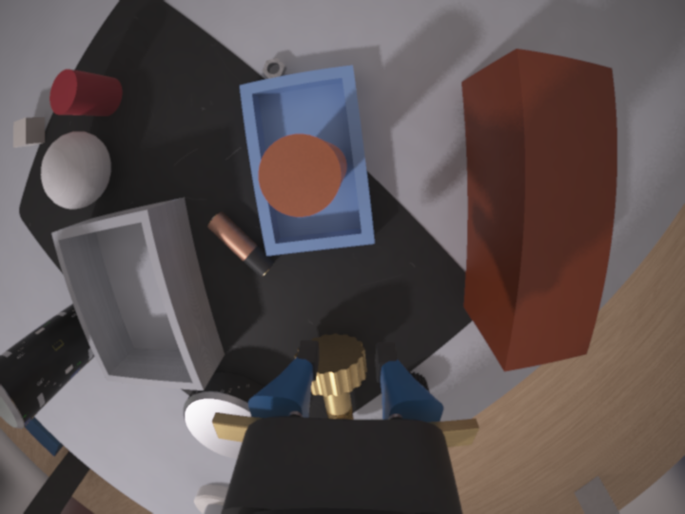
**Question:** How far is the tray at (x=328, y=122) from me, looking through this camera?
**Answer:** 7.4 in

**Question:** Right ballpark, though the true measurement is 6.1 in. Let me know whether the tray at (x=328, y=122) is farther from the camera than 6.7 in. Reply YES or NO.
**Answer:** NO

